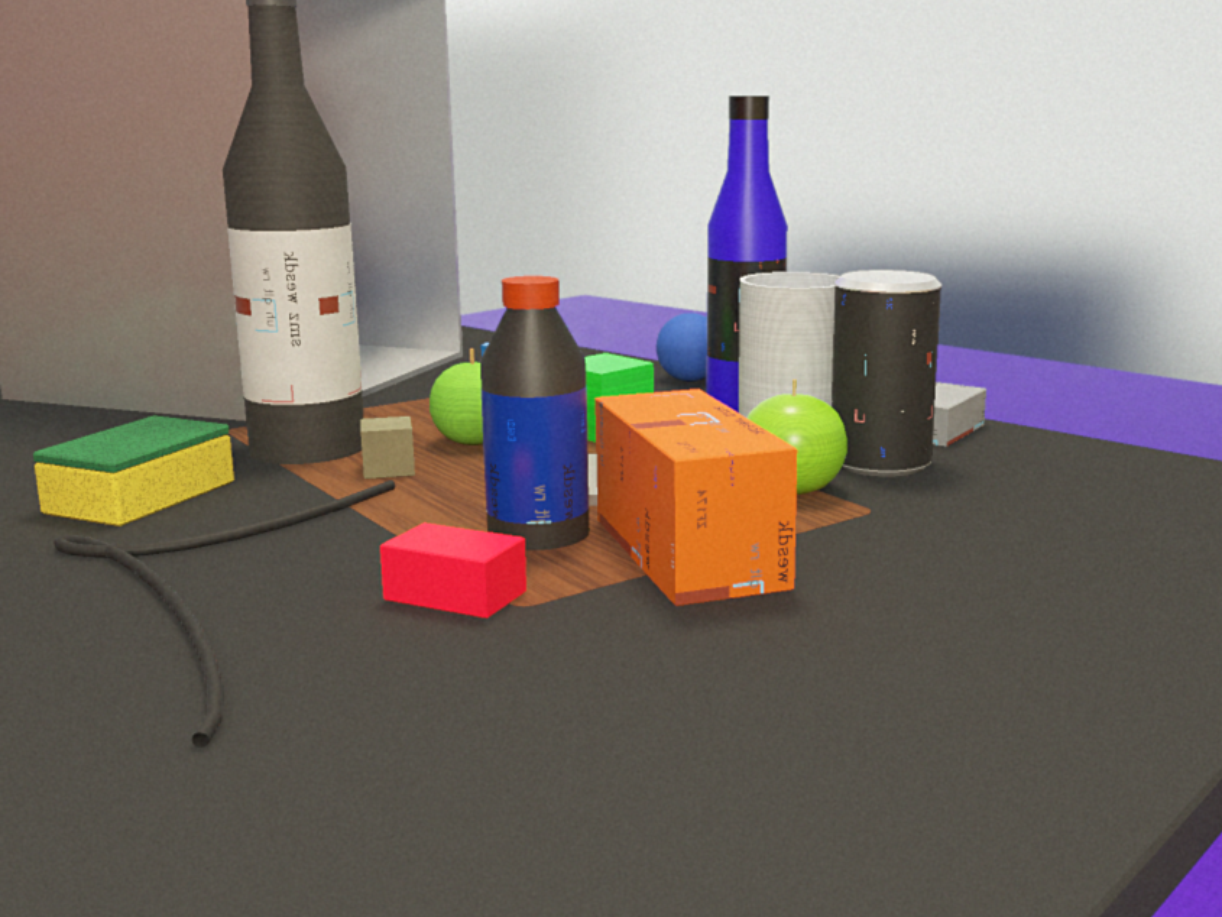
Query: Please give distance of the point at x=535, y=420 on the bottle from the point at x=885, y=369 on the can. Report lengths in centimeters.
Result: 23.9 centimeters
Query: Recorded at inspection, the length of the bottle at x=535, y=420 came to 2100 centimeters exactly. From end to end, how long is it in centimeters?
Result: It looks closer to 14.3 centimeters, so I'd double-check that 2100 centimeters.
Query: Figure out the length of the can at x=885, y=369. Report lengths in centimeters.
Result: 12.7 centimeters
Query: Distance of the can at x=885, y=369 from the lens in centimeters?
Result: 79.3 centimeters
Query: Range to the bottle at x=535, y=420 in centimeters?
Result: 66.5 centimeters
